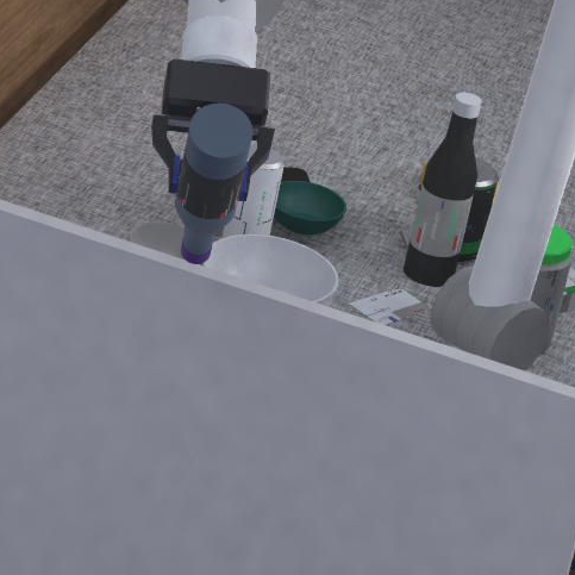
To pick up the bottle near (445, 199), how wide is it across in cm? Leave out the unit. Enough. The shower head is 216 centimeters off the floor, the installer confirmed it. 6
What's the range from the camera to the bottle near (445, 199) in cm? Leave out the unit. 410
